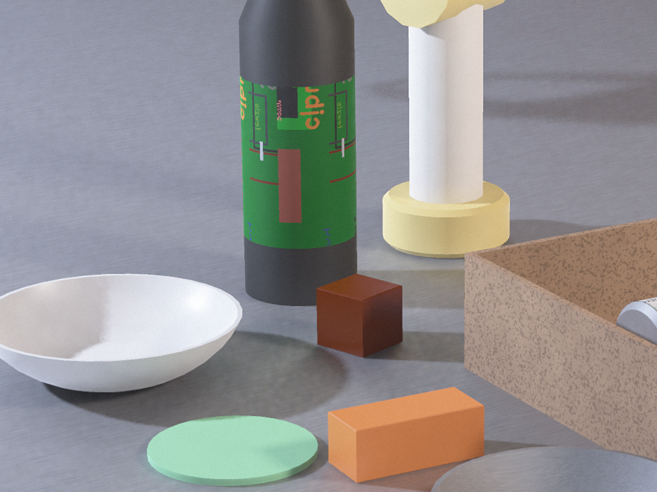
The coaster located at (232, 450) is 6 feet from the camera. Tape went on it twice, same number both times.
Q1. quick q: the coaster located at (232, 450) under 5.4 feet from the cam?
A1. no

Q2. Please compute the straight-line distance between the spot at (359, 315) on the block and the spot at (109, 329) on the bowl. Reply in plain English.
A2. It comes to 0.6 feet.

